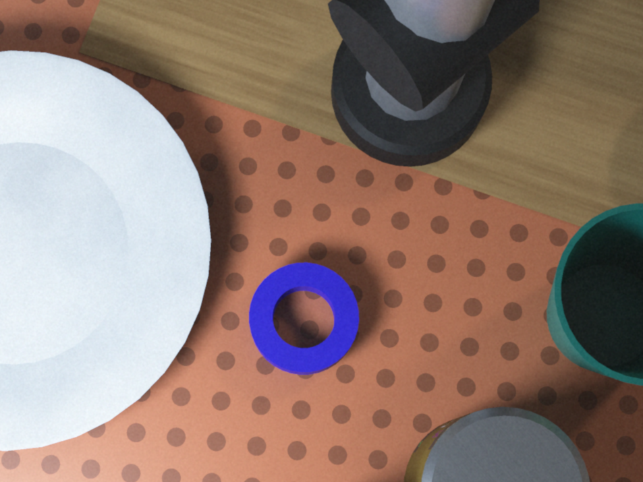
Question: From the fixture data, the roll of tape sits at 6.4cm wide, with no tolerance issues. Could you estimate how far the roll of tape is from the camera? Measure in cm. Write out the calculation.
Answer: True size ≈ 6.4 cm (as stated)
Endpoints: (249, 318), (358, 318)
Size in pixels = 358 - 249 = 109 px
Focal length ≈ 1420 px
Distance = focal length × true size / size in pixels = 1420 × 6.4 / 109 = 83.4 cm
